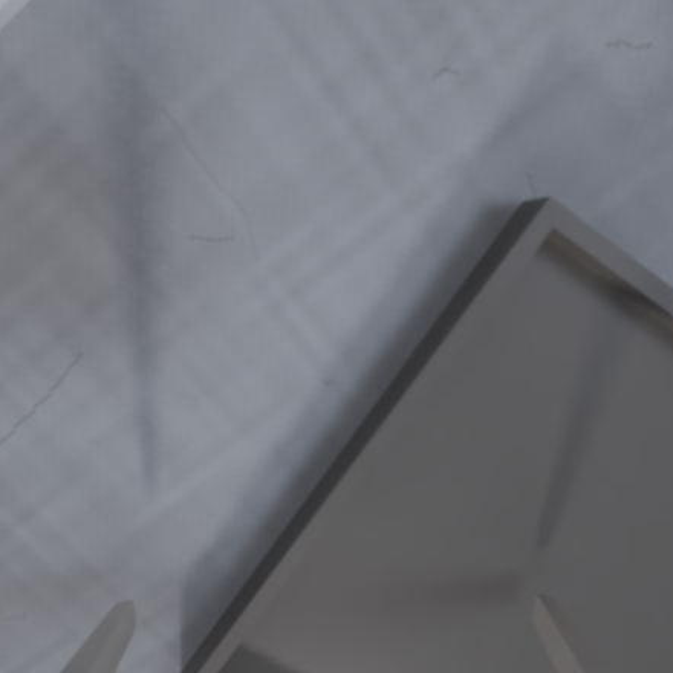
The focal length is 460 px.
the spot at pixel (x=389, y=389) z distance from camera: 8.3 cm
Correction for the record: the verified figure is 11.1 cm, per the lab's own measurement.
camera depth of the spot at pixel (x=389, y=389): 11.1 cm
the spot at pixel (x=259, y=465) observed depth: 11.9 cm
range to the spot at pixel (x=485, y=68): 9.8 cm
